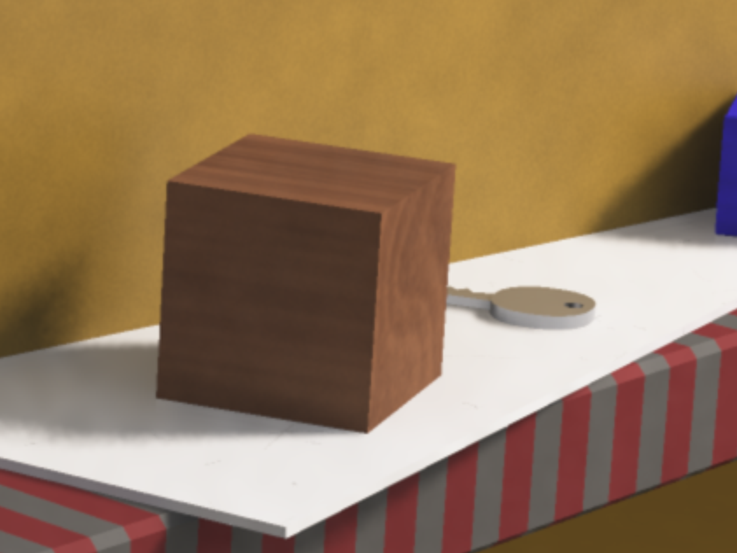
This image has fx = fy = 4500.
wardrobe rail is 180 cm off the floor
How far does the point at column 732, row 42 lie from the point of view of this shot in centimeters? Maybe 98 cm.
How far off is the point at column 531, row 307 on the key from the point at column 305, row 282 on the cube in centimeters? The distance is about 9 cm.
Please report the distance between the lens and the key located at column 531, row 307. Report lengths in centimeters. 89 cm or so.
